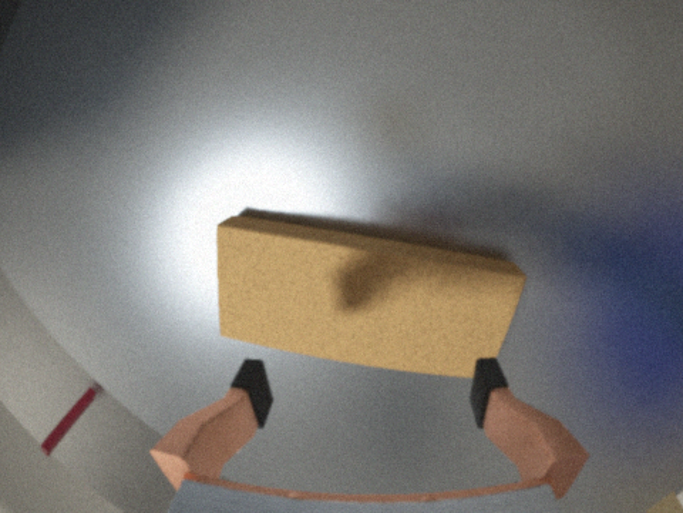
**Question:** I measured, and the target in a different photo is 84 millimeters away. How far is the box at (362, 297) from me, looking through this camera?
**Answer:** Approx. 180 millimeters.

